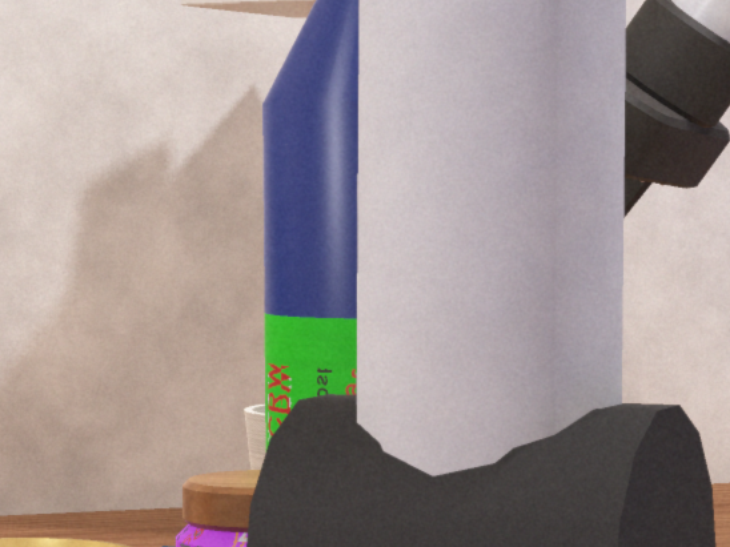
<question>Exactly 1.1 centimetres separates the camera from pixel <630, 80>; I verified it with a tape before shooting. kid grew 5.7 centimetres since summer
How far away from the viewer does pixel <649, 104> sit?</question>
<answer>128.7 centimetres</answer>
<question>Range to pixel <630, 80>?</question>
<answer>I think there's been a mix-up: it looks like 132.6 centimetres, not 1.1 centimetres.</answer>
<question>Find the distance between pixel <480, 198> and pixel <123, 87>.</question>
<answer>96.4 centimetres</answer>
